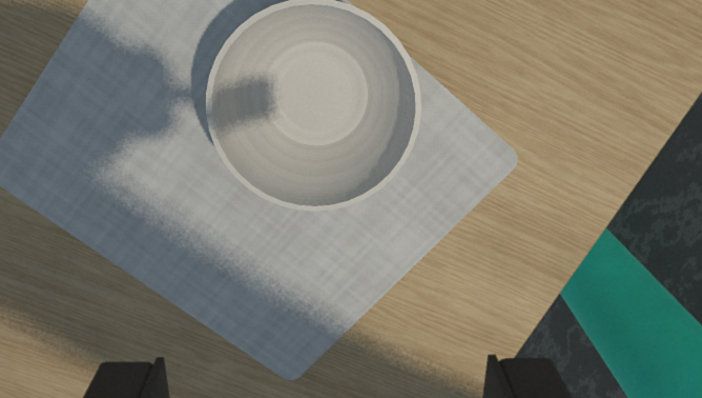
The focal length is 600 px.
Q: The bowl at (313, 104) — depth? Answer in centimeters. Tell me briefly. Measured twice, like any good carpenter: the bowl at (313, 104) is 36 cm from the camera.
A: The camera is separated from the bowl at (313, 104) by 36 cm.
